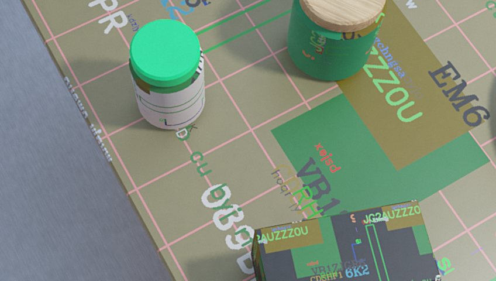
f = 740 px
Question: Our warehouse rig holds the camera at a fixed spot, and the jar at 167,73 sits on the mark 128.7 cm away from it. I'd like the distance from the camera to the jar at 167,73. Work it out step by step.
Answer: Distance from the camera = 128.7 cm (from the question)
So the depth is 128.7 cm.
